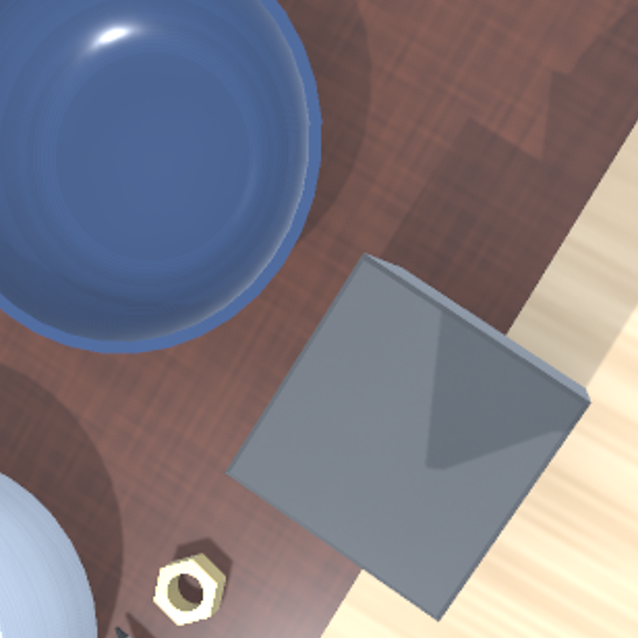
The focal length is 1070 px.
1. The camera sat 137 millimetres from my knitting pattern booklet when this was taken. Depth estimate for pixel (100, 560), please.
295 millimetres.
